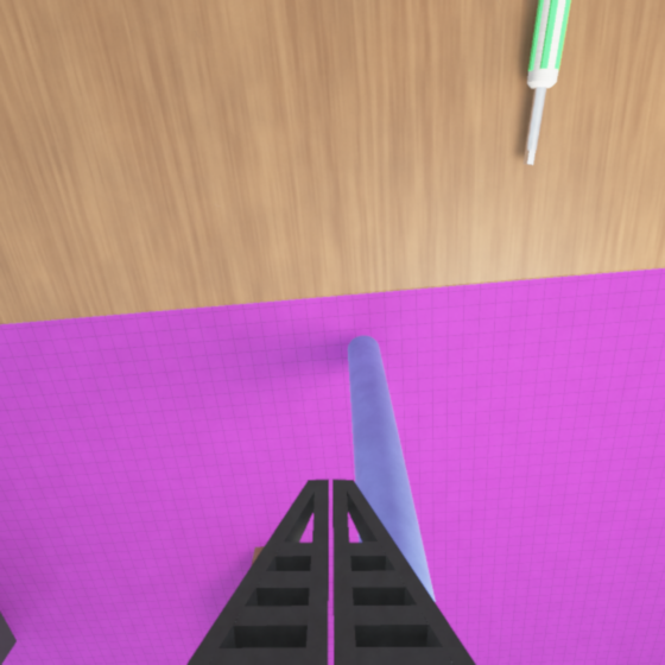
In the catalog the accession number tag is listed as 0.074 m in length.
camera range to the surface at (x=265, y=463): 1.395 m
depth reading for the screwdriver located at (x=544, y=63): 0.298 m
